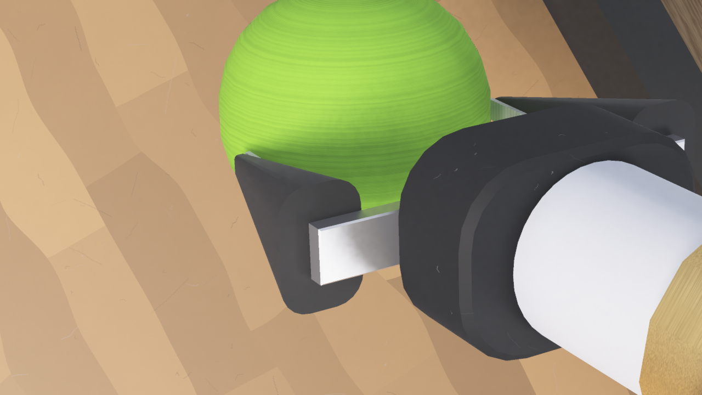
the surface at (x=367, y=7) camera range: 21 inches
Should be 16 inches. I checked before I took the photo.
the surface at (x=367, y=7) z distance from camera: 16 inches
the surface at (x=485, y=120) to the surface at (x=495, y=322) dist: 3 inches
